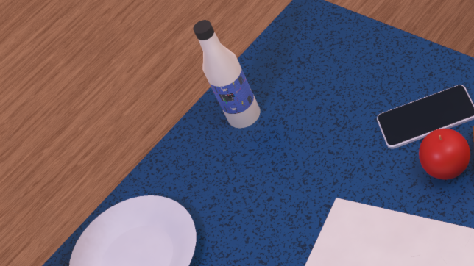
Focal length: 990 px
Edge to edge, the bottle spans 0.2 feet.
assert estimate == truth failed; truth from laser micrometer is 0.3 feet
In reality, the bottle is 0.3 feet wide.
